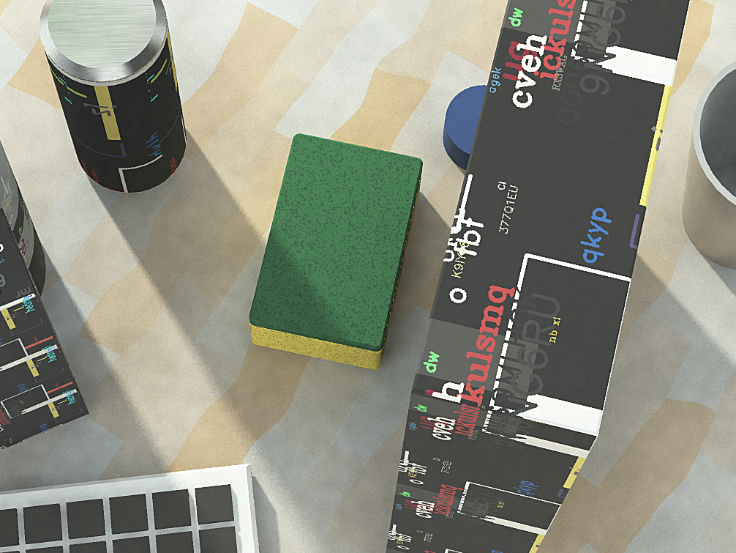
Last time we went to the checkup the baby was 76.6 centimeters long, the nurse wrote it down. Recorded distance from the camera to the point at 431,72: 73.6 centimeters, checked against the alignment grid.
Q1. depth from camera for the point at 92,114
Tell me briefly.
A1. Depth: 64.8 centimeters.

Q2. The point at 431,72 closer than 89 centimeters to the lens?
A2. Yes.

